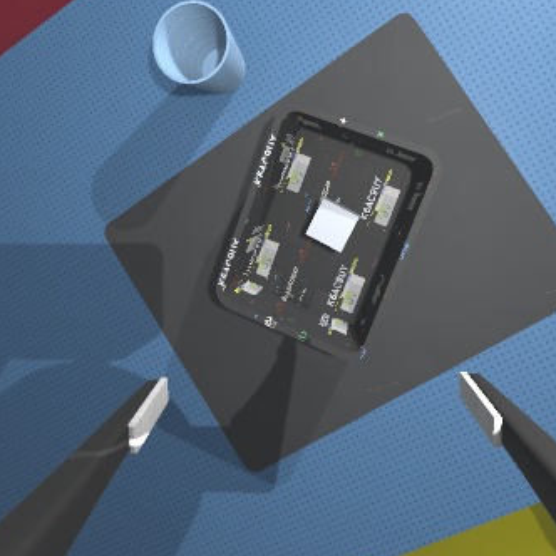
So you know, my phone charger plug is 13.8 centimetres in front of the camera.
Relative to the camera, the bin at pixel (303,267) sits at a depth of 46.1 centimetres.
